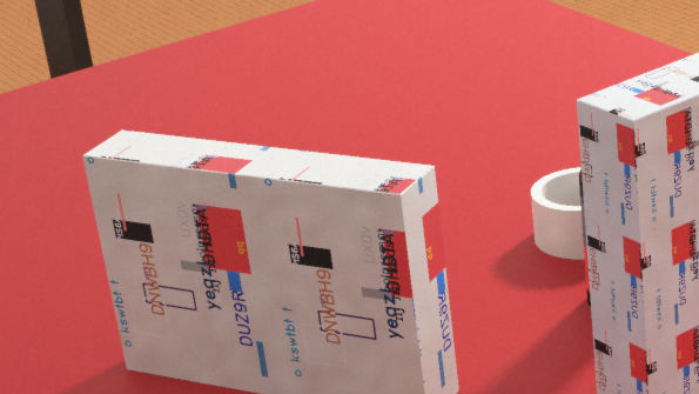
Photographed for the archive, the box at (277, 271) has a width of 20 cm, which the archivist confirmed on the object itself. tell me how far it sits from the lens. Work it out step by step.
Physical span ≈ 20.0 cm (given)
Edge pixels: (257, 392), (285, 148)
Span in pixels = √((285 - 257)² + (392 - 148)²) = 246 px
Focal length ≈ 1890 px
Distance from the camera = focal length · physical span / span in pixels = 1890 · 20.0 / 246 = 153.7 cm
